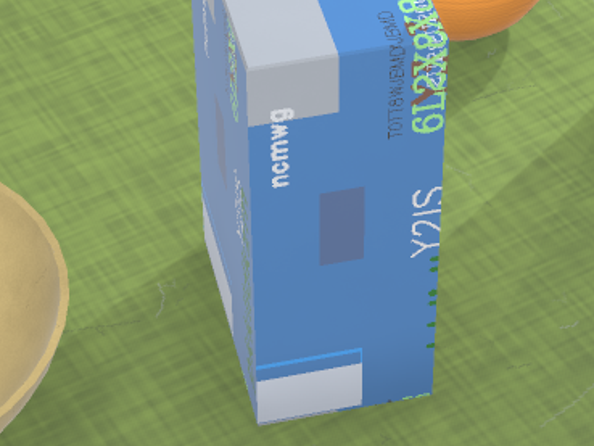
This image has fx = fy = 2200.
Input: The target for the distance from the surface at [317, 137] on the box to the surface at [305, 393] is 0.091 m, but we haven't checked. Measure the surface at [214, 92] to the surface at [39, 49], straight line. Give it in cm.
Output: 20.3 cm
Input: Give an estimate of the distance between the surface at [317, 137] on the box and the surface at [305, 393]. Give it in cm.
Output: 11.9 cm
